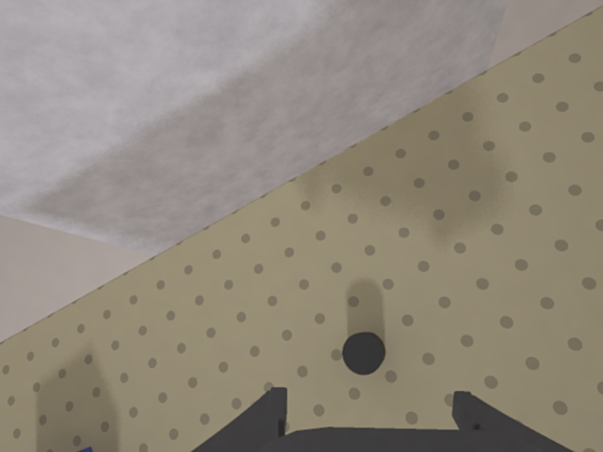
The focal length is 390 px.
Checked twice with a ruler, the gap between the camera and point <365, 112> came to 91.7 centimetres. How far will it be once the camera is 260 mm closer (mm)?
657 mm
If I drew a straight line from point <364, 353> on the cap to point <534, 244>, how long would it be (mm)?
120 mm
